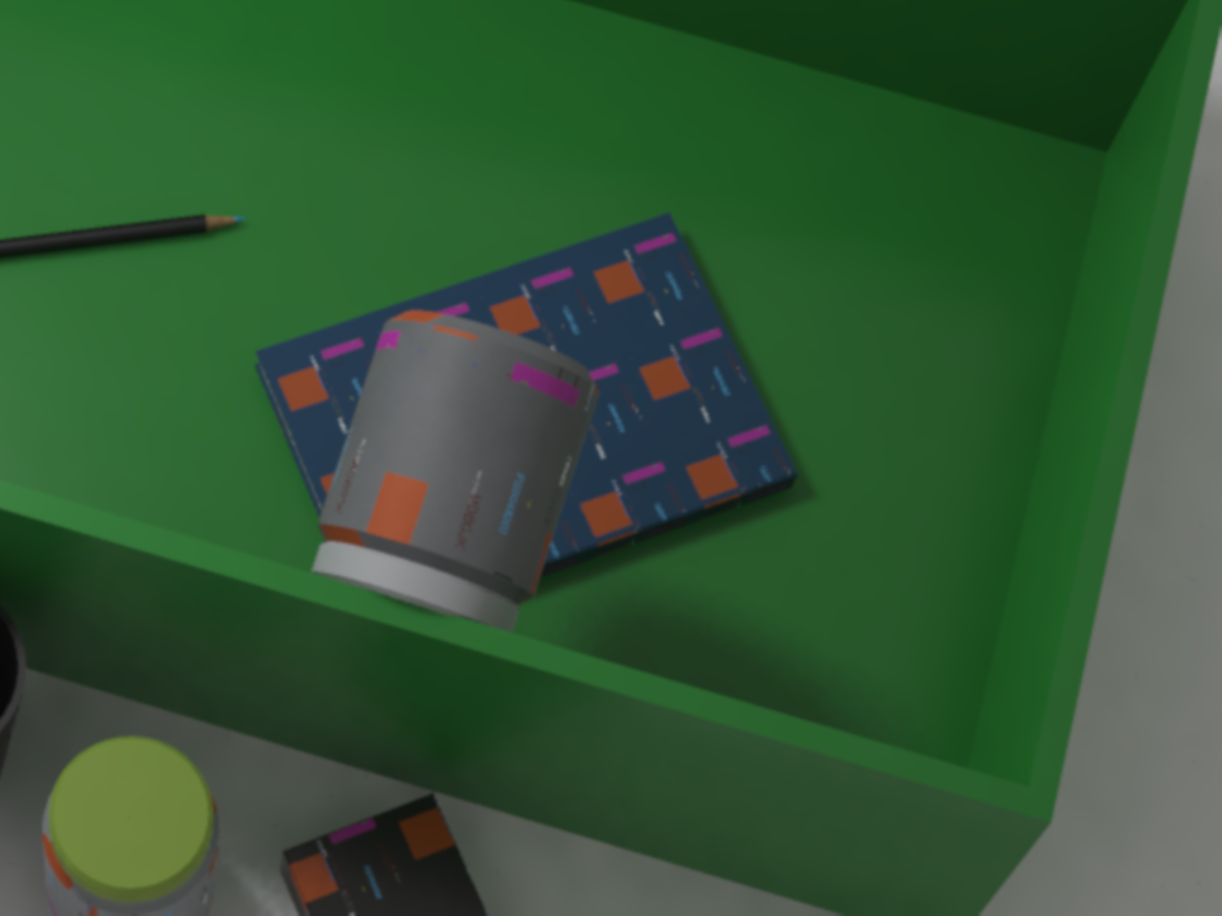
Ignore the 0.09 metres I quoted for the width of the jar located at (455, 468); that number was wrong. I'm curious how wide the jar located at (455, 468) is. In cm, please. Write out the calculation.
Depth ≈ 133.8 cm
Edge pixels: (349, 432), (562, 501)
Apparent size = sqrt((562 - 349)^2 + (501 - 432)^2) = 224 px
Focal length ≈ 3490 px
Physical size = depth * apparent size / focal length = 133.8 * 224 / 3490 = 8.6 cm
